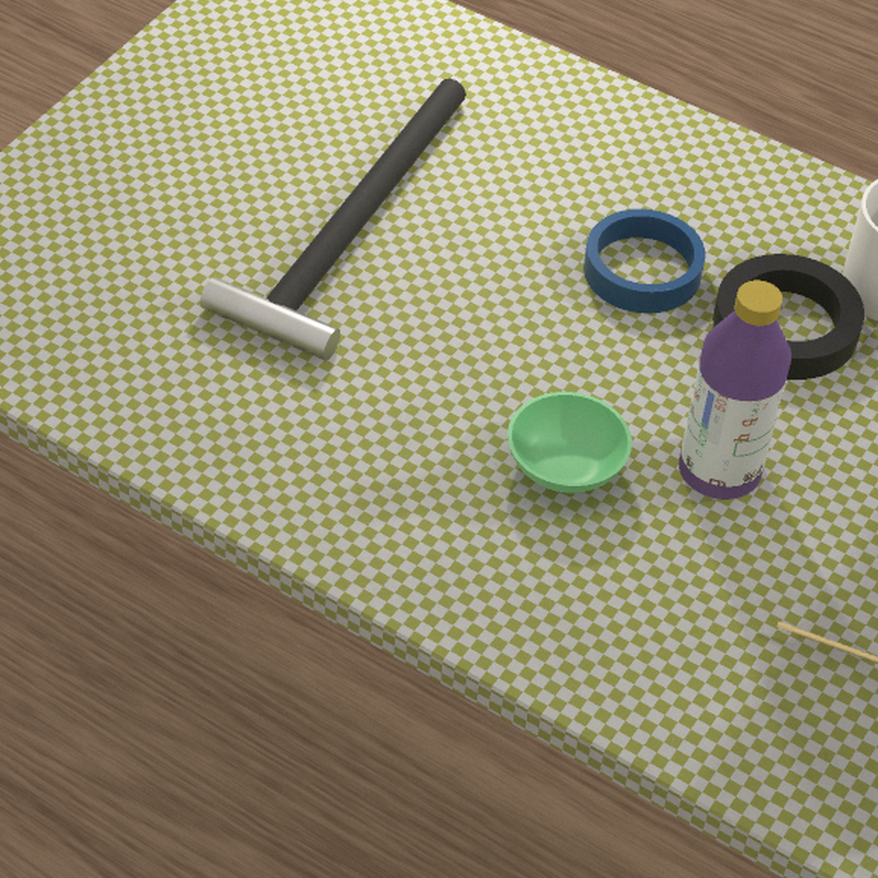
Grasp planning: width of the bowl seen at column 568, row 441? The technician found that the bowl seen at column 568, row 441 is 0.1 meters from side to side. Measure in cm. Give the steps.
Actual span ~ 10.0 cm, as given
So the width is 10.0 cm.
